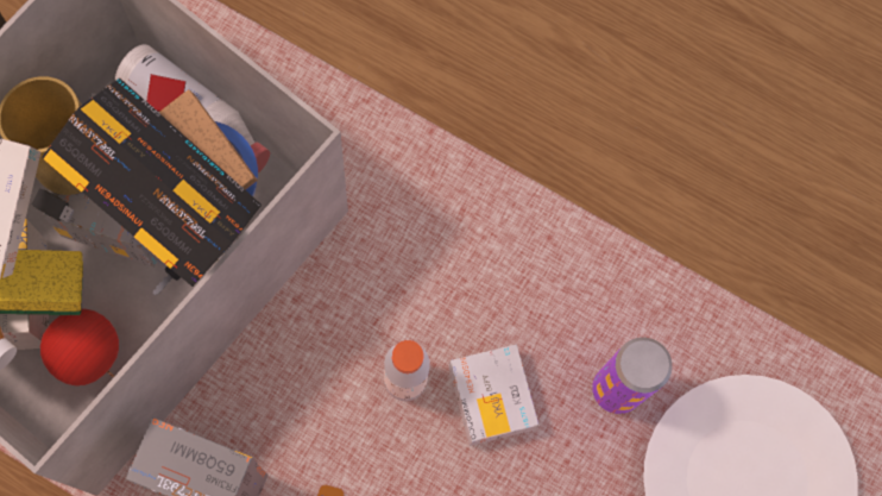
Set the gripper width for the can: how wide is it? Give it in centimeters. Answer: 4.9 cm
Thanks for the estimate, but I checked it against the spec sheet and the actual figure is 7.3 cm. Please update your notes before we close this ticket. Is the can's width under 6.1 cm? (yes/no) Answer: no
